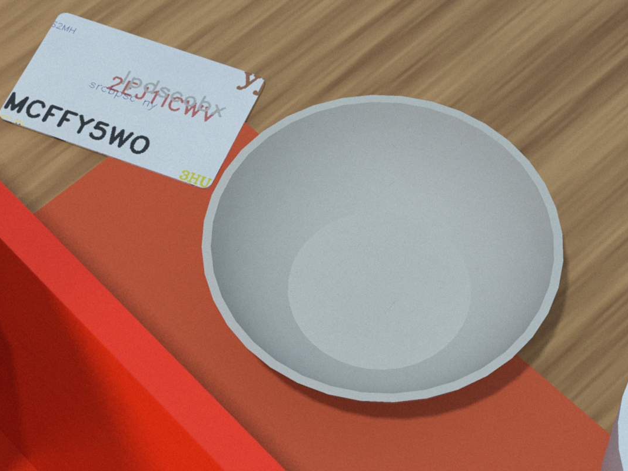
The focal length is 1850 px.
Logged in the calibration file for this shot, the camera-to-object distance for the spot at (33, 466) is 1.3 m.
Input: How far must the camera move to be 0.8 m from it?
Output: 0.5 m
